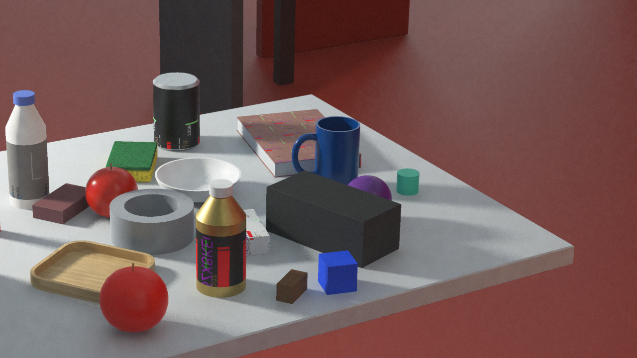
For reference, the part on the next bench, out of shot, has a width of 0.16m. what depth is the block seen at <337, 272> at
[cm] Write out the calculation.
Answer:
Physical span ≈ 5.2 cm
Endpoints: (318, 272), (357, 272)
Span in the image = 357 − 318 = 39 px
Focal length ≈ 1460 px
Distance = focal length × physical span / span in the image = 1460 × 5.2 / 39 = 194.7 cm
